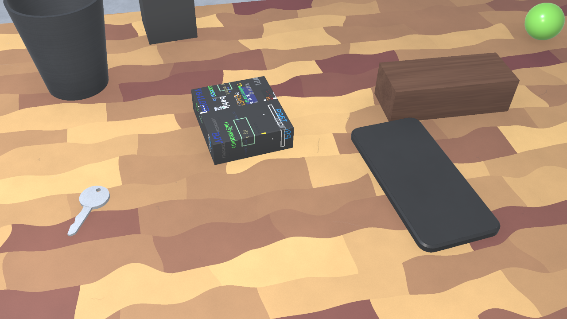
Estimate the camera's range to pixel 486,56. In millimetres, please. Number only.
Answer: 557
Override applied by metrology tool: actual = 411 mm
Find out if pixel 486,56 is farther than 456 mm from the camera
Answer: Nope
